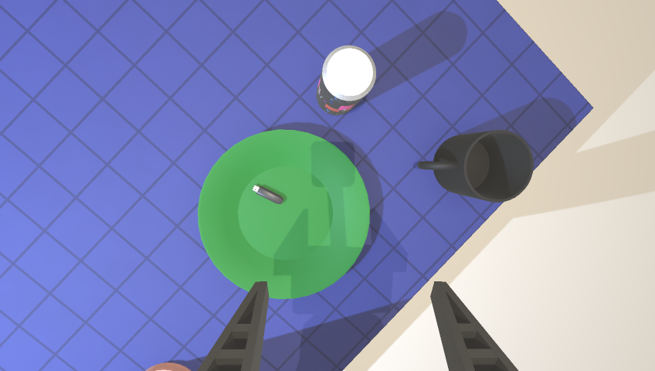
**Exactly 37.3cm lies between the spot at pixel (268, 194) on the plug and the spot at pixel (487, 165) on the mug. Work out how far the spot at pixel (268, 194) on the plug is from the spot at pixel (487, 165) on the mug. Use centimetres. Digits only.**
37.3

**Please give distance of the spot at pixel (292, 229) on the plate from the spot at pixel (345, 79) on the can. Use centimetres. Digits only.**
27.4

